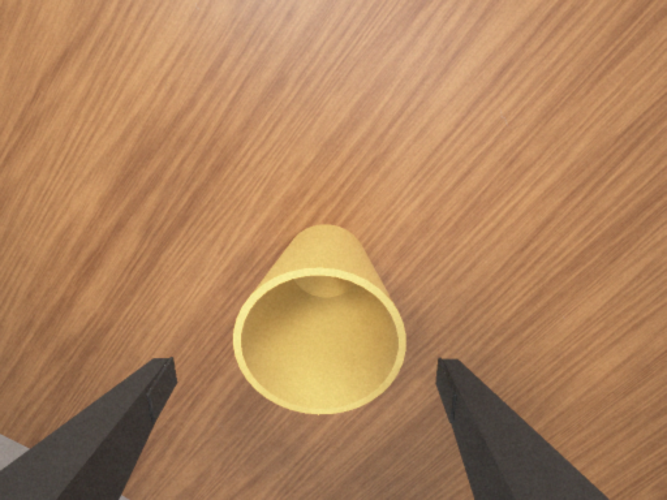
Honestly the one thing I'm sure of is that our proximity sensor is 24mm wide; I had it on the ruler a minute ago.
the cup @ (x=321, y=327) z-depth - 215mm
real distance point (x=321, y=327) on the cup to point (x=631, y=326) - 195mm
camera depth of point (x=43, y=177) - 219mm
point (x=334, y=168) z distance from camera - 216mm
